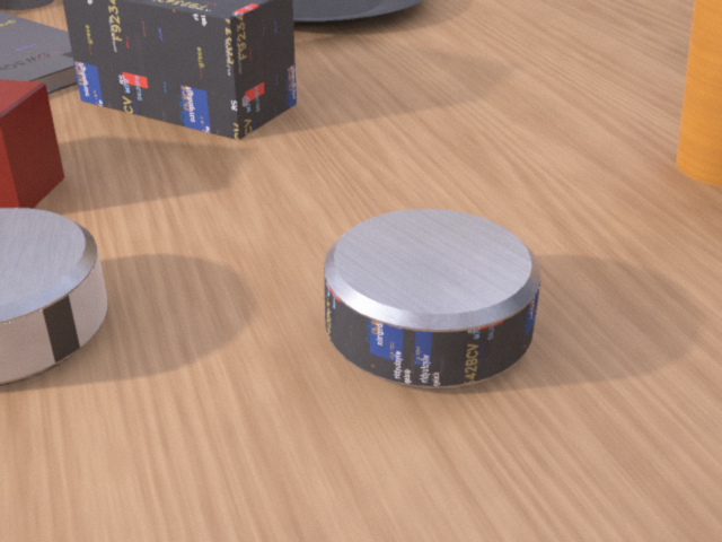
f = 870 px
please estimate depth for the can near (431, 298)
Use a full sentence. In camera coordinates, the can near (431, 298) has a depth of 31.7 cm.
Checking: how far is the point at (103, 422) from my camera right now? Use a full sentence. Measured from the camera, the point at (103, 422) is 31.3 cm away.
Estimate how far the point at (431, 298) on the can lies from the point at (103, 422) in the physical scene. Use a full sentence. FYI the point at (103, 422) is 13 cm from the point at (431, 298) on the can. Taking depth into account, the point at (431, 298) on the can and the point at (103, 422) are 13 cm apart.
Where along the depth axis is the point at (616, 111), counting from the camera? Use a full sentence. The point at (616, 111) sits 57 cm from the camera.
